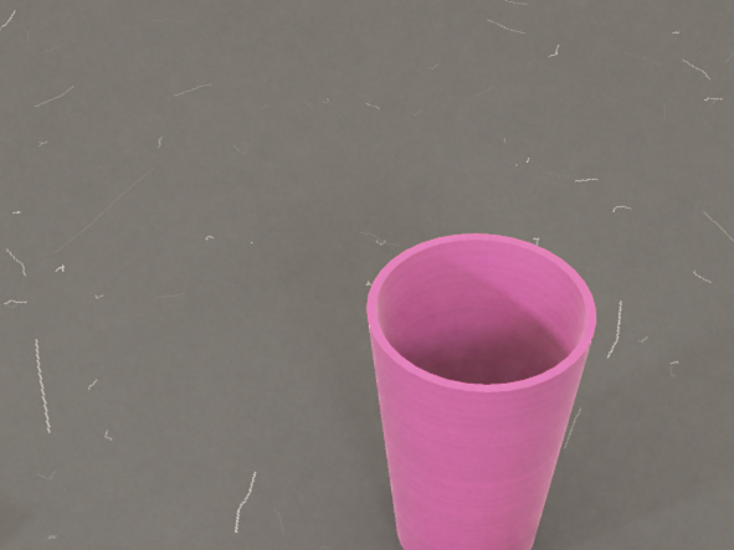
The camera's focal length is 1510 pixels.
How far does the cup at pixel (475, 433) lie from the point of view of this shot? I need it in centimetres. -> Depth: 46.3 cm.
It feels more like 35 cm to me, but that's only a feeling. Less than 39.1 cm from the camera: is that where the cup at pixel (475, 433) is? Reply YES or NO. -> NO
